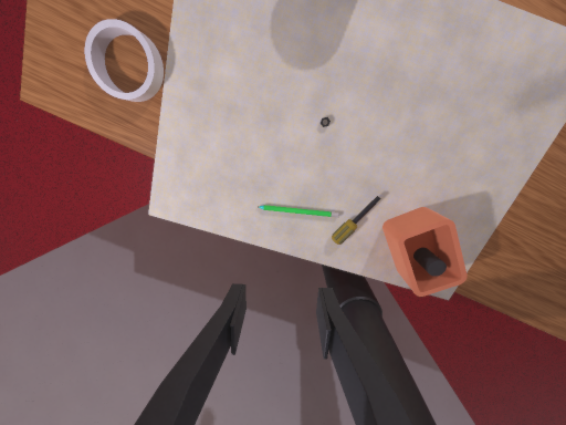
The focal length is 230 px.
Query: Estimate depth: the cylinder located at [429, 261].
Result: 365 mm.
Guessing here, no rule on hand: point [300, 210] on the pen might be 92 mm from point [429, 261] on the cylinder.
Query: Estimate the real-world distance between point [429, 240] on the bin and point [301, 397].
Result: 419 mm.
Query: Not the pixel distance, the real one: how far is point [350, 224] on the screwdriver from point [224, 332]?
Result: 292 mm.
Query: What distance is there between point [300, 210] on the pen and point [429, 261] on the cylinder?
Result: 221 mm.
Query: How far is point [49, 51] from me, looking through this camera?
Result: 324 mm.
